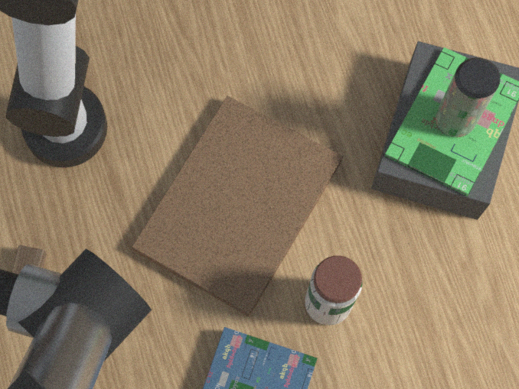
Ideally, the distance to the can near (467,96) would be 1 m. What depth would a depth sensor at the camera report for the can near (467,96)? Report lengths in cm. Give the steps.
True size: about 5.2 cm
Endpoints: (448, 88), (486, 107)
Size in pixels = sqrt((486 - 448)^2 + (107 - 88)^2) = 42 px
Focal length: about 1010 px
Distance = focal length * true size / size in pixels = 1010 * 5.2 / 42 = 125.0 cm
